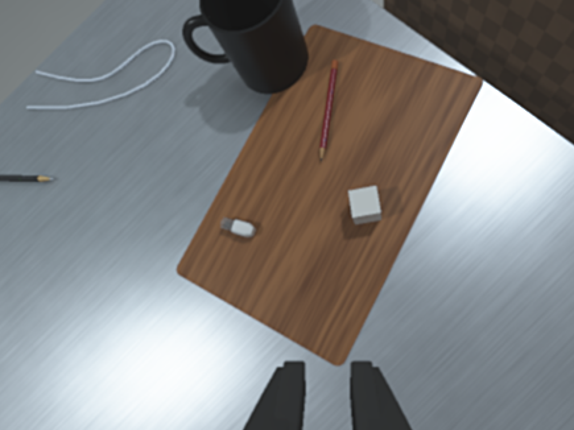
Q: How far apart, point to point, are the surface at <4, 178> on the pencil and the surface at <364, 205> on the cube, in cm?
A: 46.2 cm
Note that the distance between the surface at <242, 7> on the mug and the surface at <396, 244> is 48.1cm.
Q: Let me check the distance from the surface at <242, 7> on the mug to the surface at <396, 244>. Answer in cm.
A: 48.1 cm
